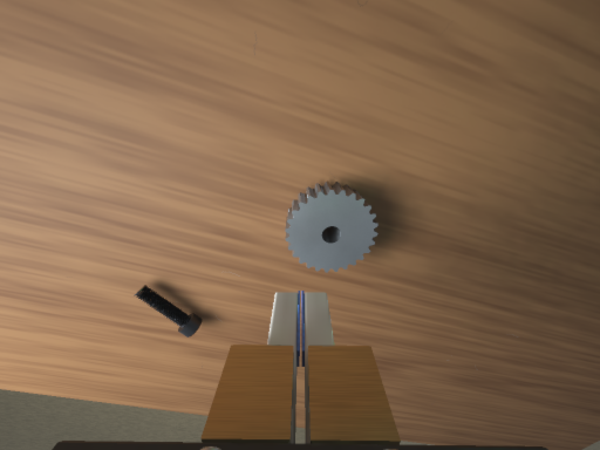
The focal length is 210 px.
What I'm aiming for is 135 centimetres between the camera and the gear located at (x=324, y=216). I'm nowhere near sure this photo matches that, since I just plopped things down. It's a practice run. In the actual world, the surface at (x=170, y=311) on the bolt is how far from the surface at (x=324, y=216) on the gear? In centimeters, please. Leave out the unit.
13.5
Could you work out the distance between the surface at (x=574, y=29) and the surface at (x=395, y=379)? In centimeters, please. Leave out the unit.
27.6
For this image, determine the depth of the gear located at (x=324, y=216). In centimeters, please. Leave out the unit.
11.7
